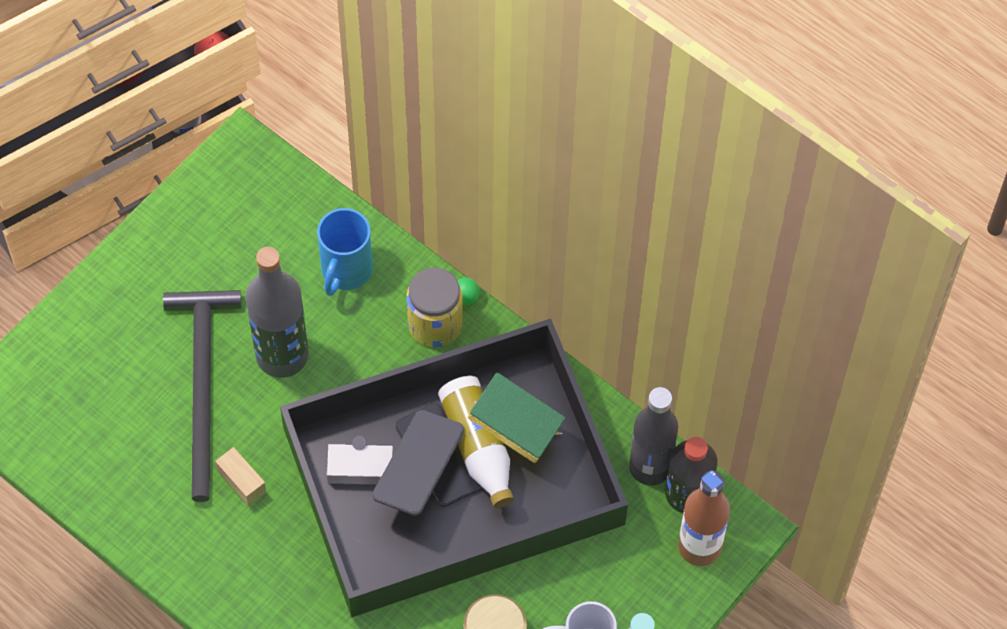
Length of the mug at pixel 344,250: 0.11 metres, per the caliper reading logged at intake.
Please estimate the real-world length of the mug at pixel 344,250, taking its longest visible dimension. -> 0.11 metres
